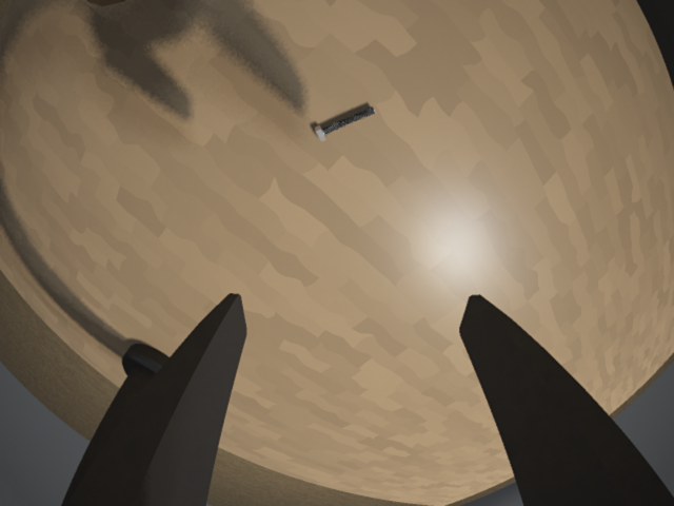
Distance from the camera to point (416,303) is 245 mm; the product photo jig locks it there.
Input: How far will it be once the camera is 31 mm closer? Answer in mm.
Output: 214
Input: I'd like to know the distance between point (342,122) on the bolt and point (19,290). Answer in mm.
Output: 542
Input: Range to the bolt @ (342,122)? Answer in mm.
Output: 173
